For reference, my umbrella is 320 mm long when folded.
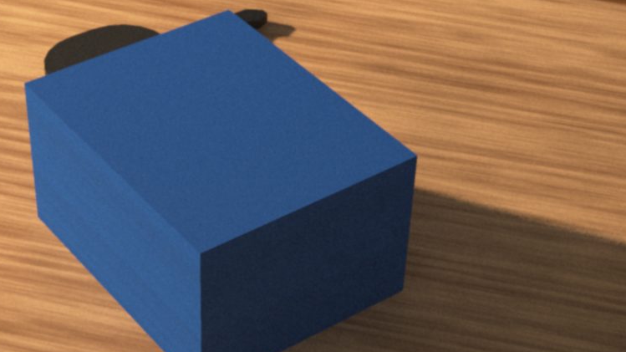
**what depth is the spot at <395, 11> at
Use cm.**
32.8cm

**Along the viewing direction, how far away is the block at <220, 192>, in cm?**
22.9cm

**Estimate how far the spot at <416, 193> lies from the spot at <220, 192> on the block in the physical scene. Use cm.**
6cm

